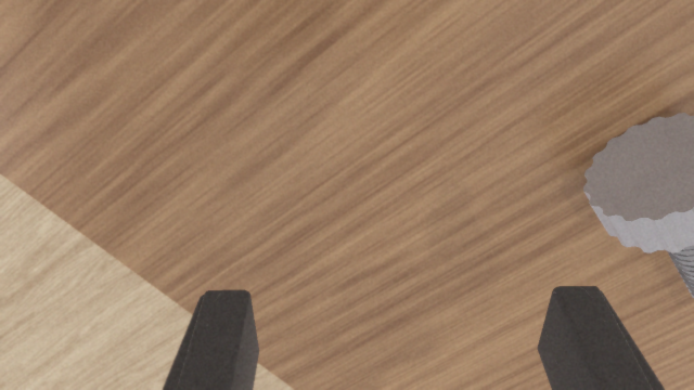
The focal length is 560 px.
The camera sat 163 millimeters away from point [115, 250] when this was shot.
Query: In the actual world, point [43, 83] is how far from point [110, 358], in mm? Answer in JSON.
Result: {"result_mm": 999}
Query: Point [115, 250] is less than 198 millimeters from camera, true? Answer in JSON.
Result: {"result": true}
